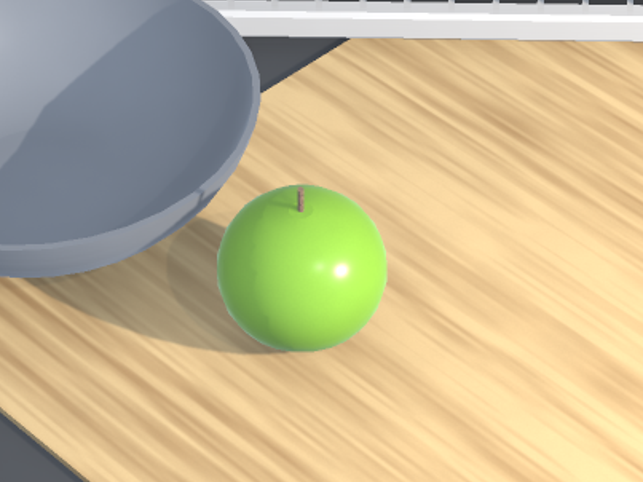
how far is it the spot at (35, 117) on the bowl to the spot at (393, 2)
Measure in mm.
164 mm.

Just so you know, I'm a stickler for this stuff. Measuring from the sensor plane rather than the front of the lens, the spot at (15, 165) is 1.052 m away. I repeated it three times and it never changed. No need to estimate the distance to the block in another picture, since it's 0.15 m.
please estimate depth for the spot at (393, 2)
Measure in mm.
1114 mm.

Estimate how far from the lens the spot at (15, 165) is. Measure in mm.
1052 mm.

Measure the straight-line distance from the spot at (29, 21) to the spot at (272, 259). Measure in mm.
203 mm.

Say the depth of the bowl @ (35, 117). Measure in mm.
1073 mm.

